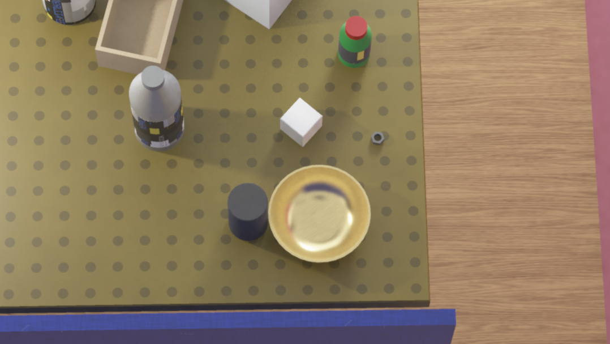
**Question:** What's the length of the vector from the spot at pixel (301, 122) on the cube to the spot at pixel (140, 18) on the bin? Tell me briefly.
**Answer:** About 0.28 m.

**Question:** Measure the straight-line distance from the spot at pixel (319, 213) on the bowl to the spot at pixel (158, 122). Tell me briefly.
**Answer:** I get 0.26 m.

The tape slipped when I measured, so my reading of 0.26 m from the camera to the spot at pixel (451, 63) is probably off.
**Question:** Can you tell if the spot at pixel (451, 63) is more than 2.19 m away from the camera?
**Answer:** yep

